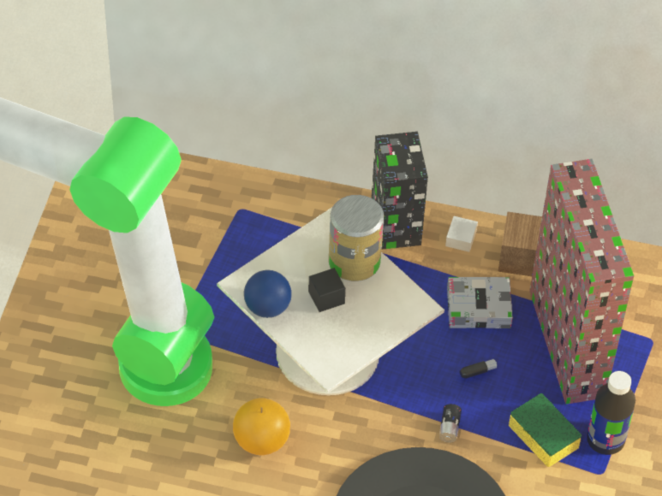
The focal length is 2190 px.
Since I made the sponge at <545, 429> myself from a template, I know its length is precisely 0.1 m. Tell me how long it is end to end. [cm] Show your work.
Real size ≈ 10.0 cm (as stated)
So the length is 10.0 cm.
